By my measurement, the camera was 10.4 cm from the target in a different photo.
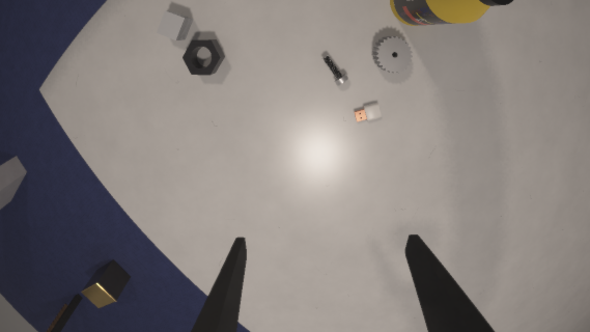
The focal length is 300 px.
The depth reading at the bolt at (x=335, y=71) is 30.4 cm.
